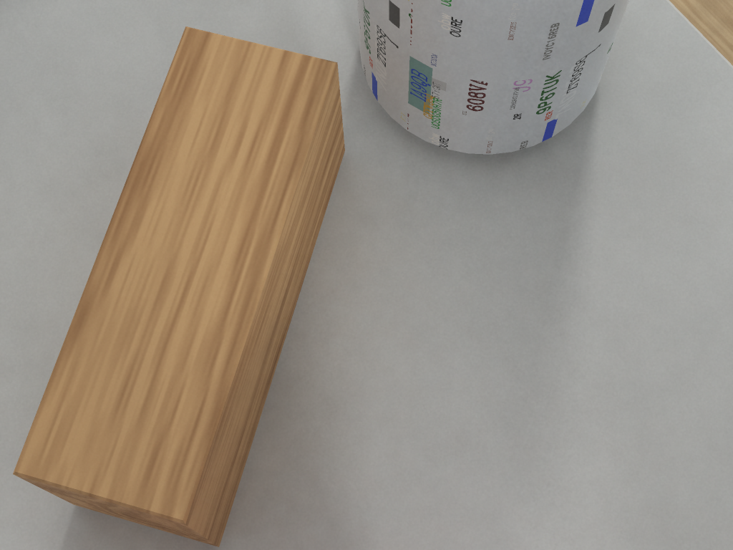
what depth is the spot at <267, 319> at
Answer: ~28 centimetres.
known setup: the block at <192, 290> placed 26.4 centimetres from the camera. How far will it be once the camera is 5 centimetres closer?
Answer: 21.4 centimetres.
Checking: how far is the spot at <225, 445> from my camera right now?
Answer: ~26.8 centimetres.
